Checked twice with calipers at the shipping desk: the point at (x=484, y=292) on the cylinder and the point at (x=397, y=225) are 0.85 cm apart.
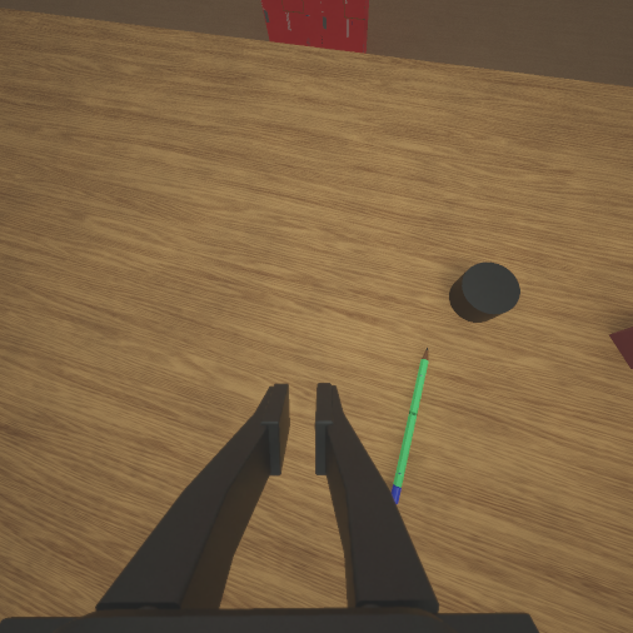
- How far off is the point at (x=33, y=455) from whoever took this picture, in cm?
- It's roughly 29.9 cm from the lens.
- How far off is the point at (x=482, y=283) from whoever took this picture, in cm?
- The depth is 25.6 cm.
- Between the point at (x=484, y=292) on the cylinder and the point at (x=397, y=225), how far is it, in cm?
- It looks closer to 12.3 cm, so I'd double-check that 0.85 cm.
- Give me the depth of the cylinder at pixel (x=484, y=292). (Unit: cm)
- Estimated at 25.4 cm.
